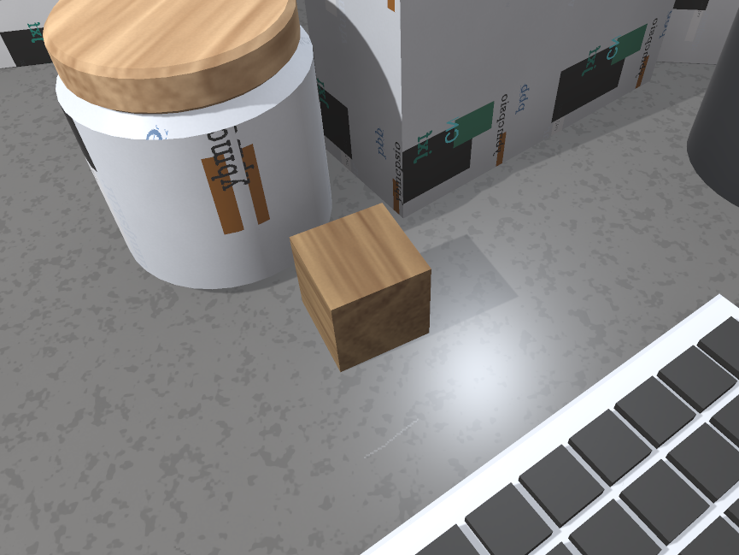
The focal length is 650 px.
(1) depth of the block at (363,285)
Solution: Around 202 mm.
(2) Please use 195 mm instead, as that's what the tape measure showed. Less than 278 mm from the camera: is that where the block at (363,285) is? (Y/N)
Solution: Y
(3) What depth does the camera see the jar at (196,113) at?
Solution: 183 mm.
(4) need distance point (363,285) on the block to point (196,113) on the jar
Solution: I get 68 mm.
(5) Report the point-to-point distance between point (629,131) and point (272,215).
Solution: I get 172 mm.
